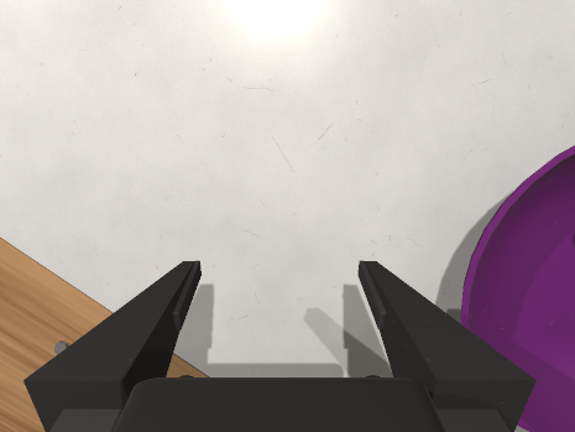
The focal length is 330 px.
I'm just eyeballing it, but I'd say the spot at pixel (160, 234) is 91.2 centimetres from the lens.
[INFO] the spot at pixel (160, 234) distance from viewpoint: 15.7 centimetres.
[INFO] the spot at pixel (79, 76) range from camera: 14.1 centimetres.
